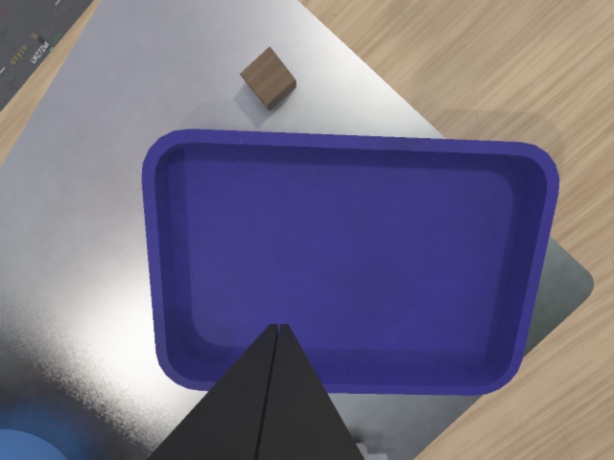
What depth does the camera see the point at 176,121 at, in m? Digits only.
0.214
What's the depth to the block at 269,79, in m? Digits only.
0.188
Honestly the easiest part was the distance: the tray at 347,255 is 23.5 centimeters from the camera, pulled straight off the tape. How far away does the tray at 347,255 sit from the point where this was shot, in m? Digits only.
0.235
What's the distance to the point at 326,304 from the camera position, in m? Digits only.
0.244
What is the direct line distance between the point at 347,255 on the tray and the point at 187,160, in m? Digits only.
0.128
